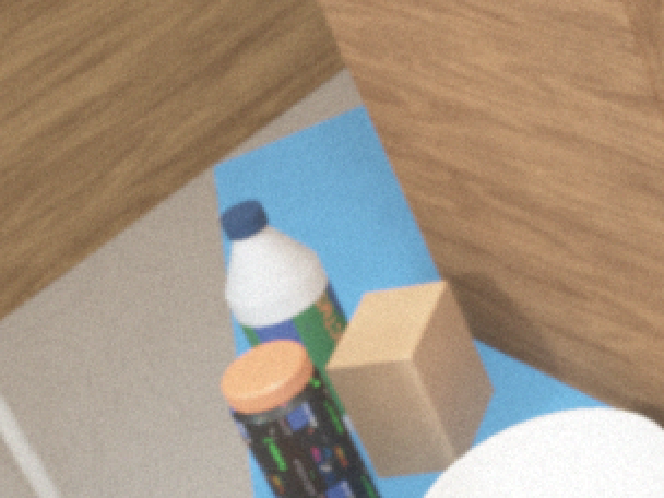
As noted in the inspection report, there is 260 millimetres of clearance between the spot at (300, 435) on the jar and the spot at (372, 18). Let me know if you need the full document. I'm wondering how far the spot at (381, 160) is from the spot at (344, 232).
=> Straight line: 110 millimetres.
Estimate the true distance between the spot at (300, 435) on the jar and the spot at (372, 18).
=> 260 millimetres
